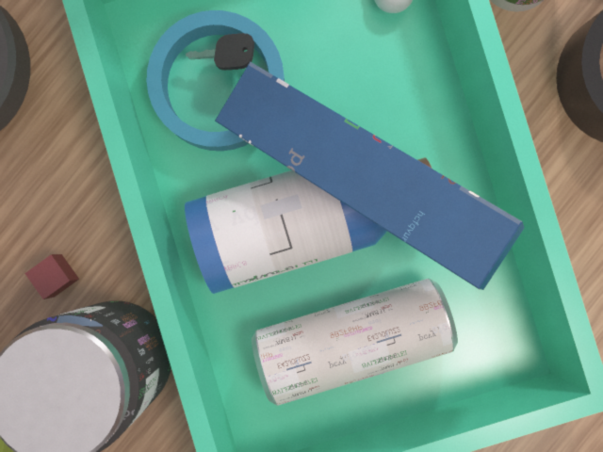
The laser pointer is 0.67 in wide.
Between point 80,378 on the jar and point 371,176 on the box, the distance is 8 in.
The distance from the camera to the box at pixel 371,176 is 16 in.
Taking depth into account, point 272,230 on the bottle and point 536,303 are 8 in apart.
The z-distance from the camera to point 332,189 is 17 in.
